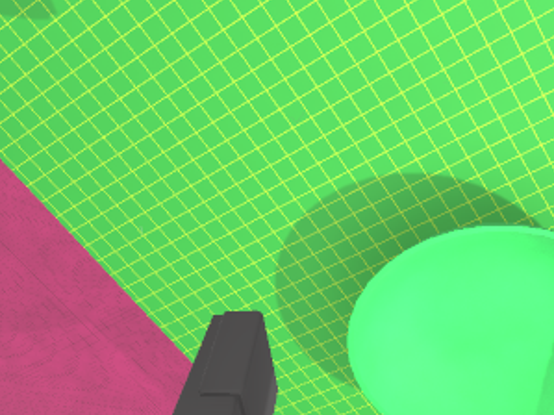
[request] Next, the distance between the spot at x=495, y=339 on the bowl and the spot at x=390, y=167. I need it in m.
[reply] 0.115m
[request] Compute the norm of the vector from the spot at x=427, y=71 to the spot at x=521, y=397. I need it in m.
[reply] Close to 0.188m.
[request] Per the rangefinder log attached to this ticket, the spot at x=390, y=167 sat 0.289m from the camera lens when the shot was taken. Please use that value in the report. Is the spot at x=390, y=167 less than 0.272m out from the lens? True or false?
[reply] false
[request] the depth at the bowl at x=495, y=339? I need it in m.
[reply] The depth is 0.322m.
